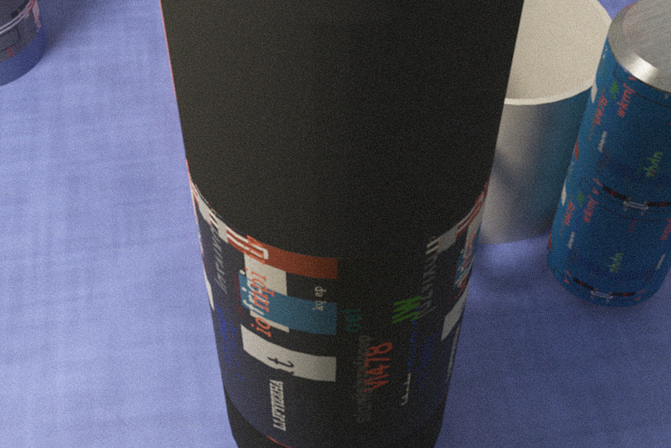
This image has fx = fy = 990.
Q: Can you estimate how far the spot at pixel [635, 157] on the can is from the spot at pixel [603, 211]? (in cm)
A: 3.4 cm
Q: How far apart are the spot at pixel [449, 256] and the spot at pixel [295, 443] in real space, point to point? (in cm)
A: 10.5 cm
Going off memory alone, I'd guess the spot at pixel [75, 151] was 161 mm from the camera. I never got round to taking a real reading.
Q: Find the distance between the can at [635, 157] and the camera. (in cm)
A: 35.8 cm
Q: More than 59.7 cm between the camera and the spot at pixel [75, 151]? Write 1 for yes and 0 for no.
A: 0
